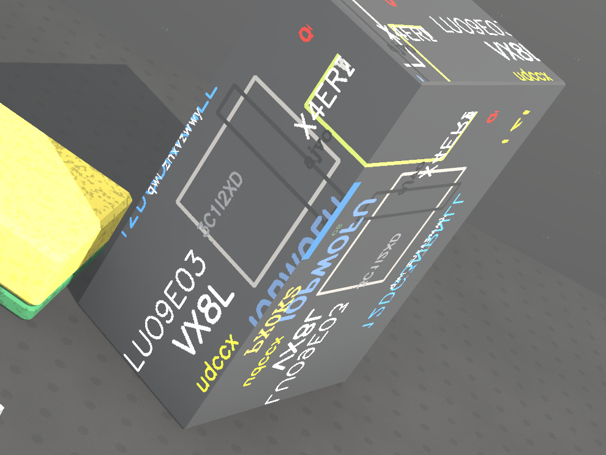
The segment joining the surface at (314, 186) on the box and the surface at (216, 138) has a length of 4.2 cm.
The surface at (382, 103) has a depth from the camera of 44 cm.
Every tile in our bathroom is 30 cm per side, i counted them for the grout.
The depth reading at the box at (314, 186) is 45.7 cm.
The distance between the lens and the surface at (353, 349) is 55.7 cm.
